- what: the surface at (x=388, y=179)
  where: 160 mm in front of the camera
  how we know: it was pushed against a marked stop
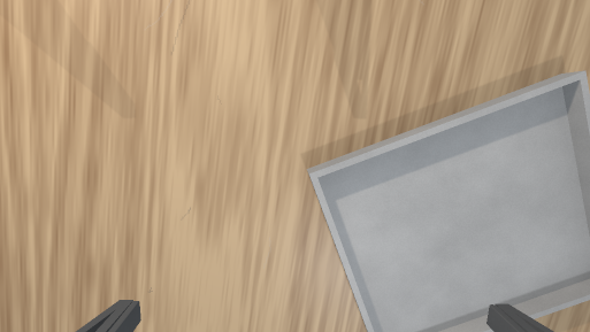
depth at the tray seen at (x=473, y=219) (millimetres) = 168
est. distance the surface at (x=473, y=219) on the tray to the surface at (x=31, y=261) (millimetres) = 256
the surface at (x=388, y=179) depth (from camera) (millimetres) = 160
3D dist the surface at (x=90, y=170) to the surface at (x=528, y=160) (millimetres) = 243
